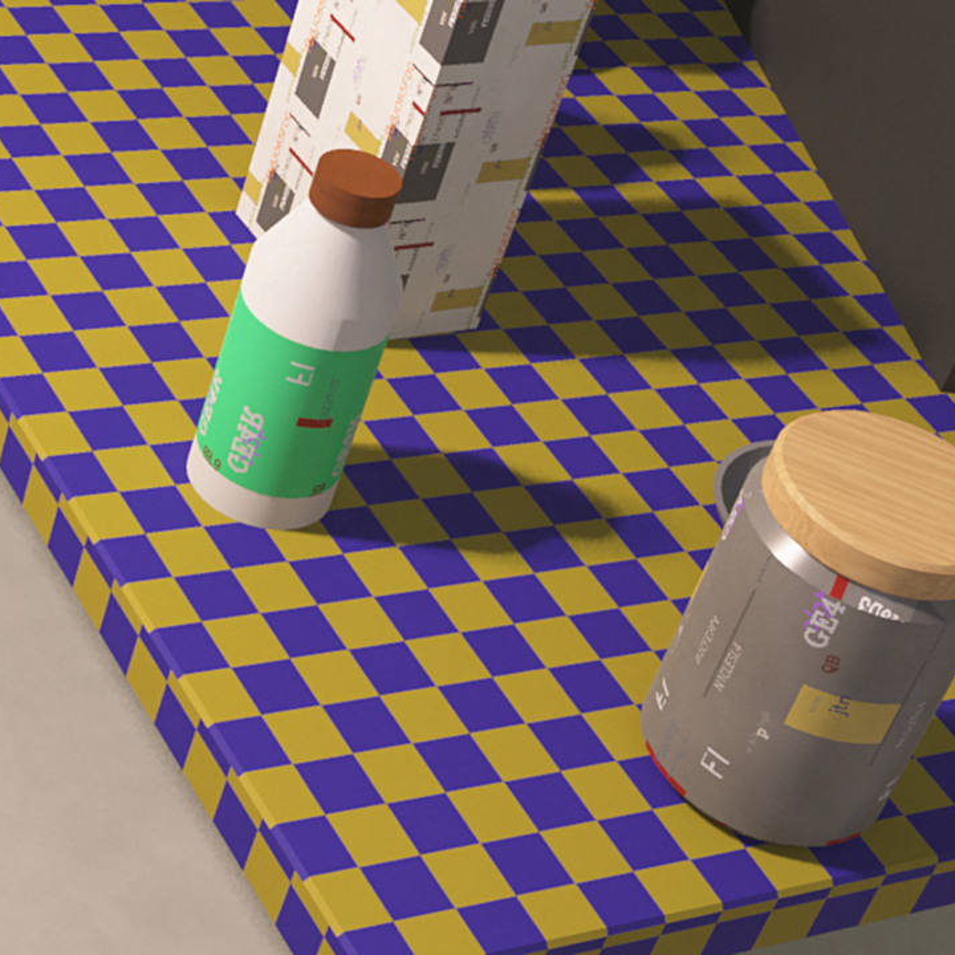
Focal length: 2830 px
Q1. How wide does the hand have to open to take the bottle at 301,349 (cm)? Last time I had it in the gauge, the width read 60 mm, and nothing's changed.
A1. 6 centimeters

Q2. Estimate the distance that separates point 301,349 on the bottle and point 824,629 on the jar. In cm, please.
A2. Approximately 22.6 centimeters

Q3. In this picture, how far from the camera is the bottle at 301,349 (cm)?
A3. Approximately 109.2 centimeters

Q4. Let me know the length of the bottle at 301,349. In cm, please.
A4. Approximately 16 centimeters

